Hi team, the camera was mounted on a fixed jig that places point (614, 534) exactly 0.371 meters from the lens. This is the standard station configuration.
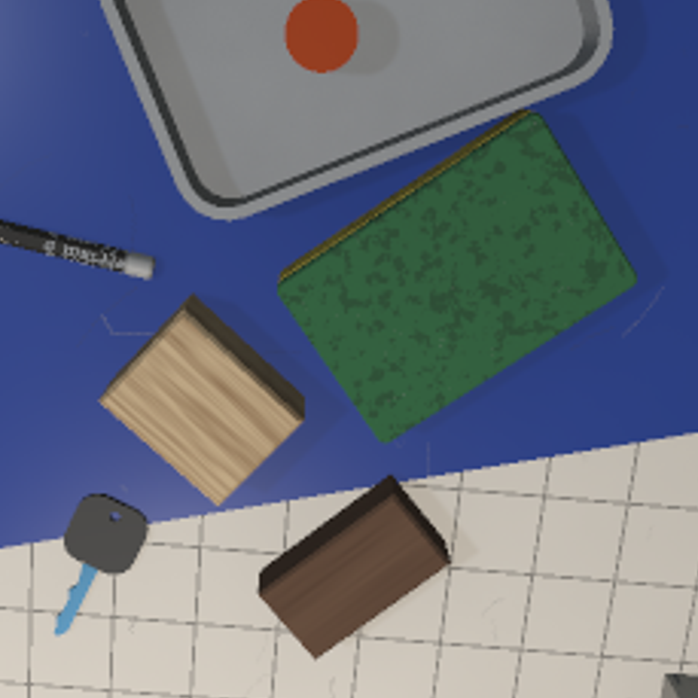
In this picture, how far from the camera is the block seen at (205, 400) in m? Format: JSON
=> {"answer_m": 0.333}
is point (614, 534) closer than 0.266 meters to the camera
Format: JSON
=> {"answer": false}
